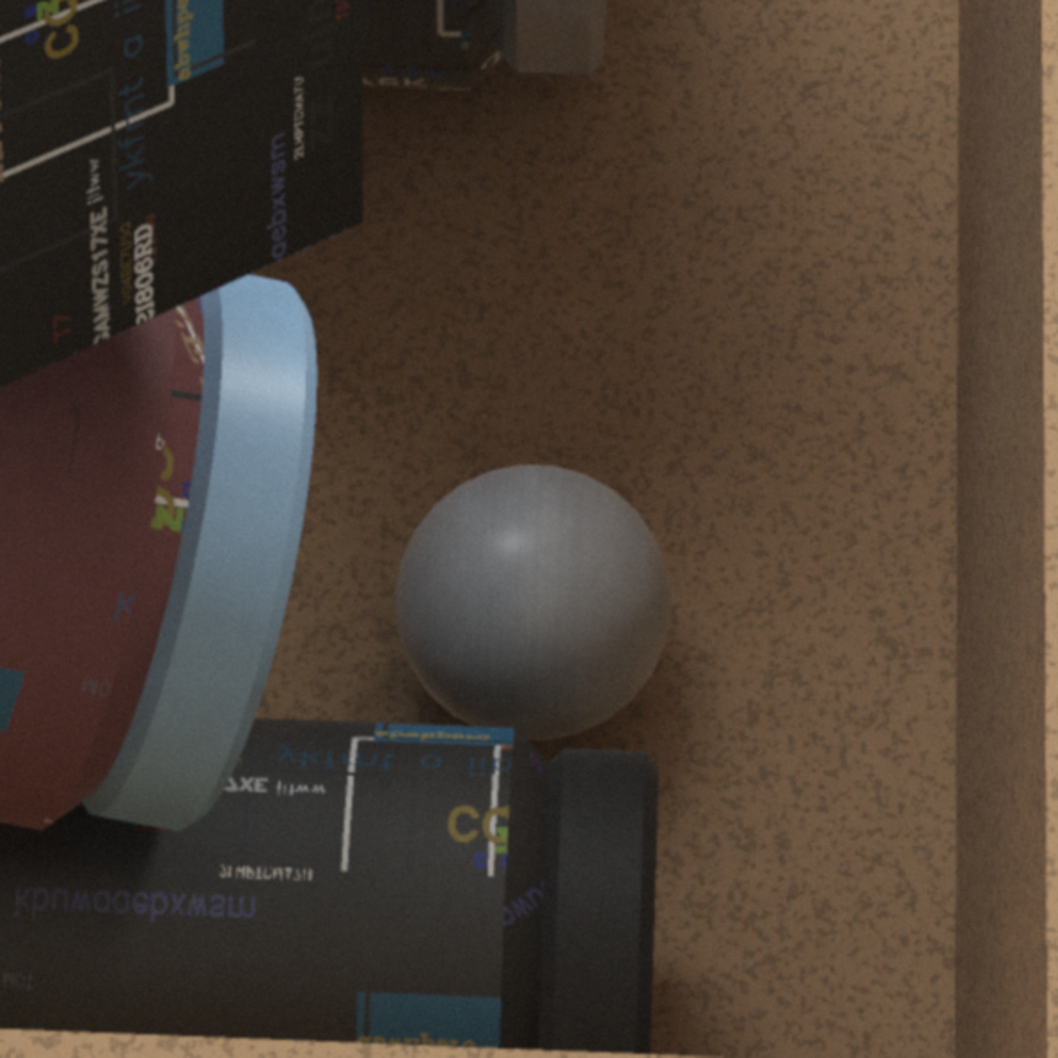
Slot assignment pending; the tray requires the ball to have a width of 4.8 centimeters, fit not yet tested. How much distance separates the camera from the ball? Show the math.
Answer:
Actual size ≈ 3.9 cm
Edge pixels: (400, 566), (666, 635)
Size in the image = √((666 − 400)² + (635 − 566)²) = 275 px
Focal length ≈ 6020 px
Distance = focal length × actual size ÷ size in the image = 6020 × 3.9 ÷ 275 = 85.4 cm
